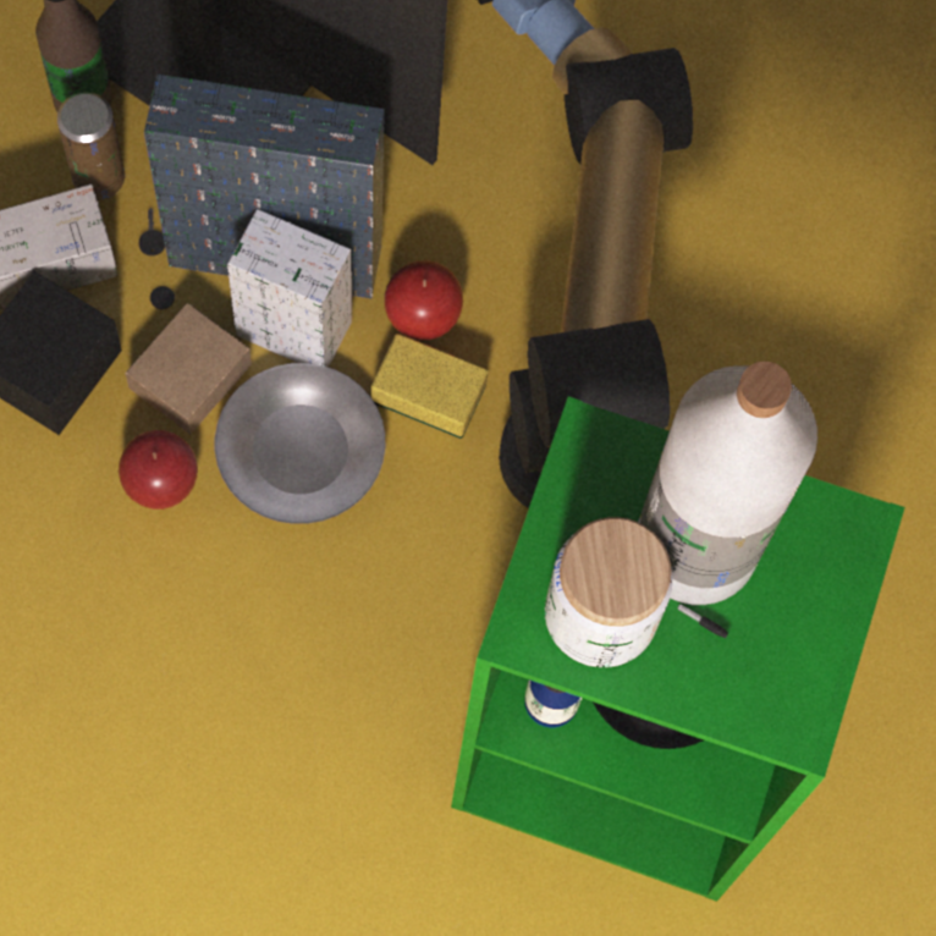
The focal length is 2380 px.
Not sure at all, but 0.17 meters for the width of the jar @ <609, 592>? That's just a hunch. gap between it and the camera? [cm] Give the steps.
Physical size ≈ 7.7 cm
Edges: (553, 573), (664, 610)
Size in pixels = √((664 − 553)² + (610 − 573)²) = 117 px
Distance from the camera = focal length × physical size / size in pixels = 2380 × 7.7 / 117 = 156.6 cm
